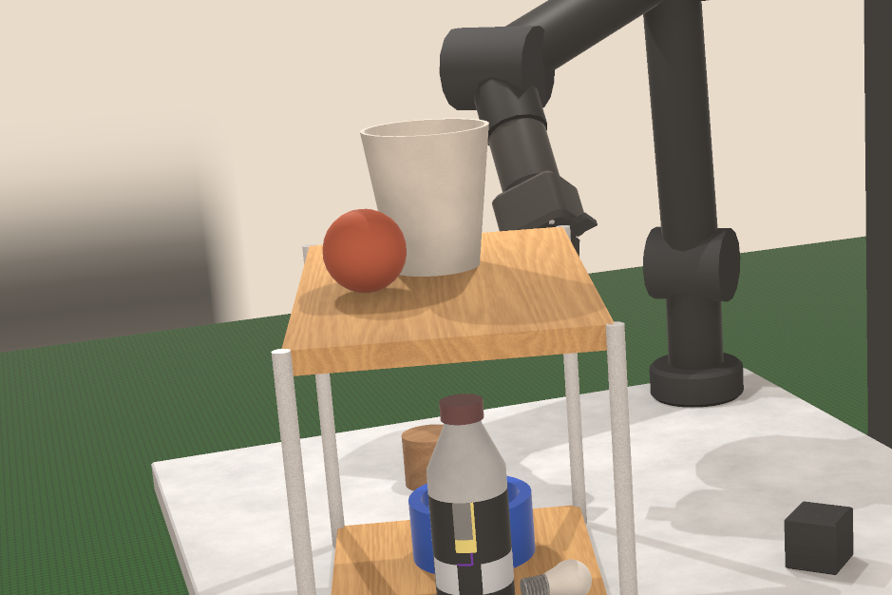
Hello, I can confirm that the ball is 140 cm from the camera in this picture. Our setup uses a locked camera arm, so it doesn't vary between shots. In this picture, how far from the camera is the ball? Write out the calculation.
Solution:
Distance = 140.0 cm, as given
So the depth is 140.0 cm.
